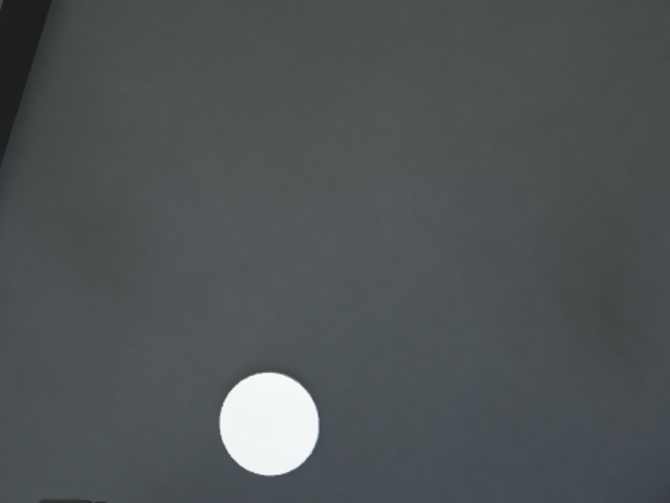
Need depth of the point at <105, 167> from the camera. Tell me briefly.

157 mm or so.

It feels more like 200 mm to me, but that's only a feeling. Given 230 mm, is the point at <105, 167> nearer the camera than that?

yes

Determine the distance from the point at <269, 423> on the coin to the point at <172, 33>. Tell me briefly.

My estimate is 91 mm.

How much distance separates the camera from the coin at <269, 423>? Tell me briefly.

Somewhere near 146 mm.

